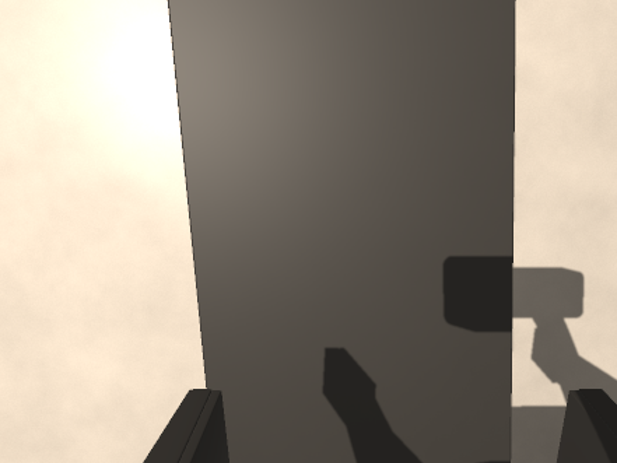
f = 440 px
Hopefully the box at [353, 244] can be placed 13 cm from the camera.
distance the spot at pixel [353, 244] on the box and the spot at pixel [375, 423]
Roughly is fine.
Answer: Approx. 7 cm.
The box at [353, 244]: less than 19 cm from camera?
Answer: Yes.
